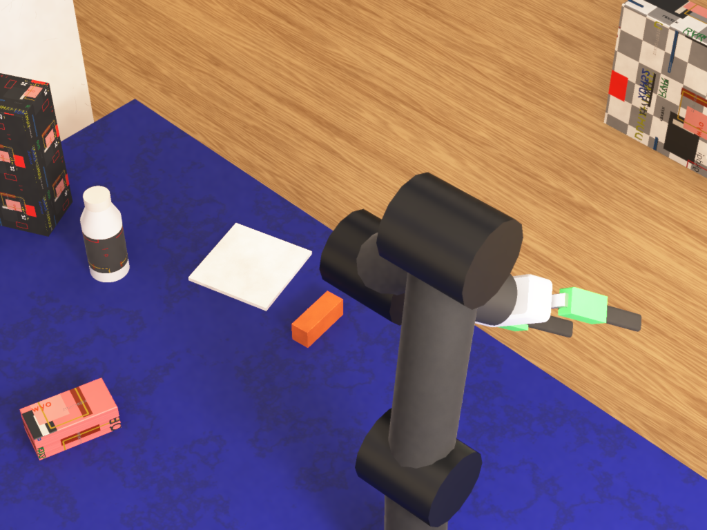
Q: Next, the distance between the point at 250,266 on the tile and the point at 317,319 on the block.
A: 0.13 metres.
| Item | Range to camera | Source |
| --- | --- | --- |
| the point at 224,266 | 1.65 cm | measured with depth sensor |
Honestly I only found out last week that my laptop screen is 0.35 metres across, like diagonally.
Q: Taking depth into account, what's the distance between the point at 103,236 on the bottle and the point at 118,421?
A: 0.23 metres.
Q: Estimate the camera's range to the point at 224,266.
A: About 1.65 metres, going by the photo. Is 1.65 cm a typo?
